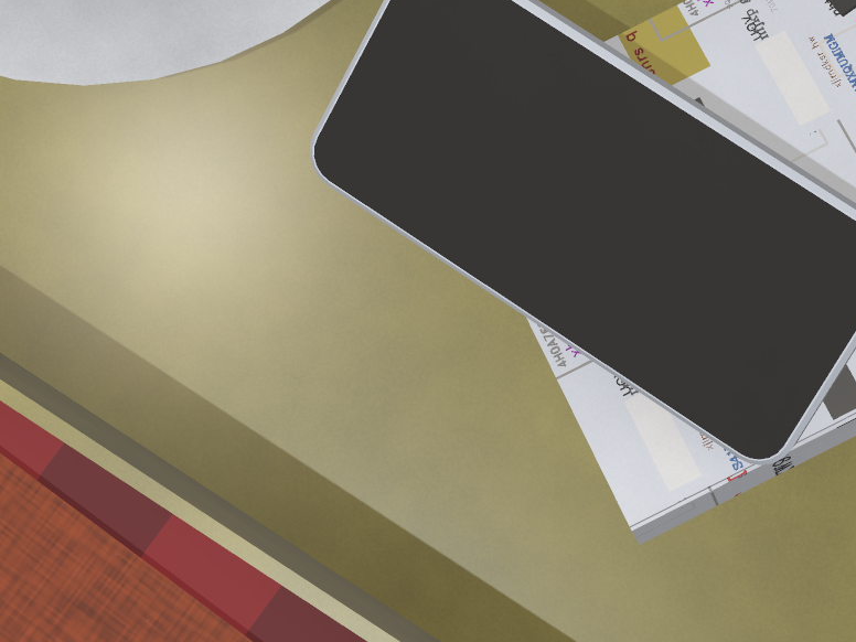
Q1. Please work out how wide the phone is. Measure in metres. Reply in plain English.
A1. roughly 0.074 m

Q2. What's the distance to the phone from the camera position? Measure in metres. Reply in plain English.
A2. Its depth is about 0.7 m.

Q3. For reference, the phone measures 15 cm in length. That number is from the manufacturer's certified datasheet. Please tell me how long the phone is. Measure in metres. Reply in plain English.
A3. You said it's 0.15 m.

